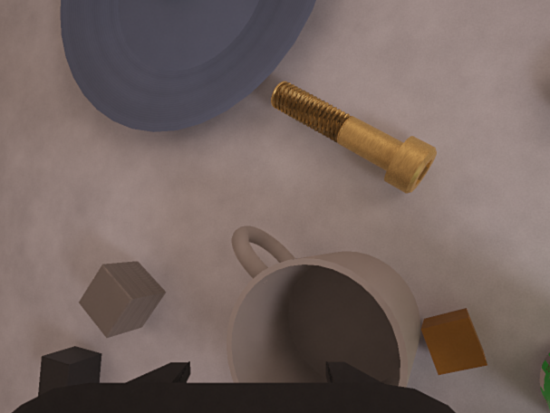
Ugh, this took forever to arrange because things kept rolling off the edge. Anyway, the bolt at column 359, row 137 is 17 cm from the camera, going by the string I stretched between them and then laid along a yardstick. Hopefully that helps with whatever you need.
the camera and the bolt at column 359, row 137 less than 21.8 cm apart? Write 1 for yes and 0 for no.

1

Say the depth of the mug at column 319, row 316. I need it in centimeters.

18.8 cm

